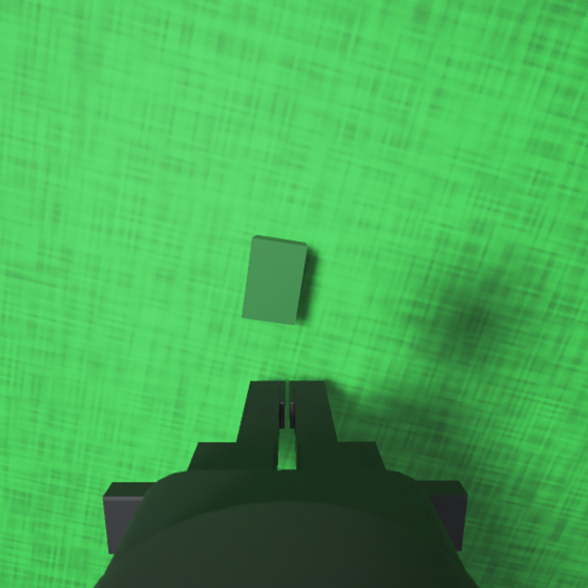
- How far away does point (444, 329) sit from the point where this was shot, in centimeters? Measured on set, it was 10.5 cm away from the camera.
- 10.5 cm
